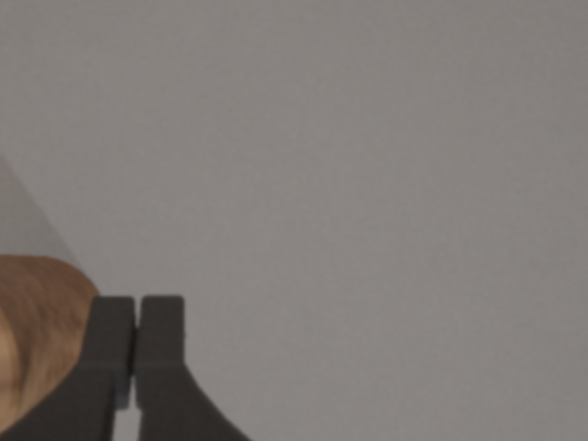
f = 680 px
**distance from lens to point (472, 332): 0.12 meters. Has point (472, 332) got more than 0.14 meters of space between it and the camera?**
no

